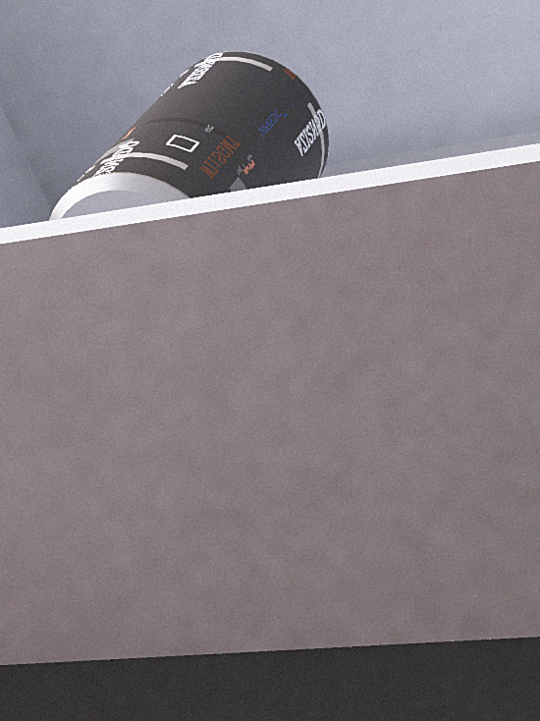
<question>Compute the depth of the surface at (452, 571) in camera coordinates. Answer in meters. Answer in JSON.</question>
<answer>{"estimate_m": 0.532}</answer>
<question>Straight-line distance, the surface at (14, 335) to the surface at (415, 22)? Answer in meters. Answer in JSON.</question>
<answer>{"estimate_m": 0.305}</answer>
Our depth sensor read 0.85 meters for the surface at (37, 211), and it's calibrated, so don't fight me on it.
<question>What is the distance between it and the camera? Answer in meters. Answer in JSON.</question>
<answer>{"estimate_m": 0.85}</answer>
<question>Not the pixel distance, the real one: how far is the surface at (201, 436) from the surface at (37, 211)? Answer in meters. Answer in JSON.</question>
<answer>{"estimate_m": 0.355}</answer>
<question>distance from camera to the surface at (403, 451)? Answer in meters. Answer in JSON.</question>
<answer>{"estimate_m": 0.506}</answer>
